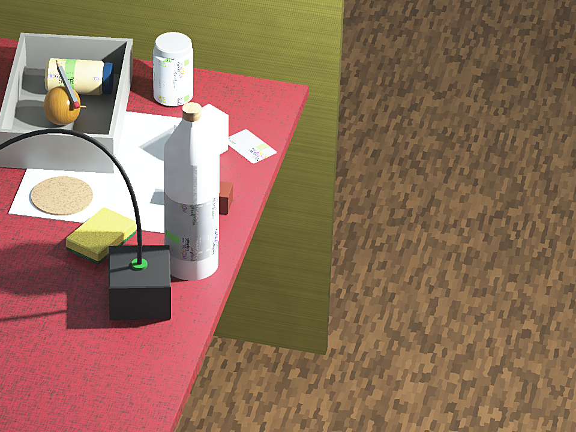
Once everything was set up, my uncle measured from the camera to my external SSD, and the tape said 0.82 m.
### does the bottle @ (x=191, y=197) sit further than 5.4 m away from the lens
nope

